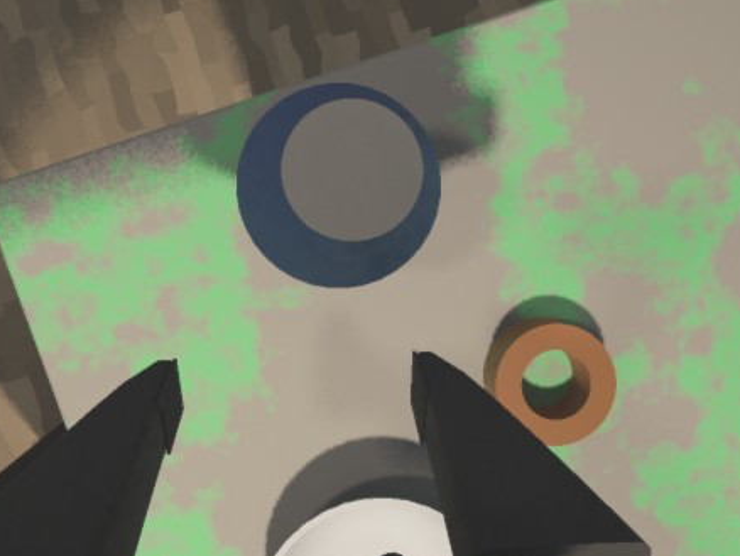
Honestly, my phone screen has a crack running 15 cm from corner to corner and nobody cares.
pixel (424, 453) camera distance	29.4 cm
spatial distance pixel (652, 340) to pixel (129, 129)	85.7 cm
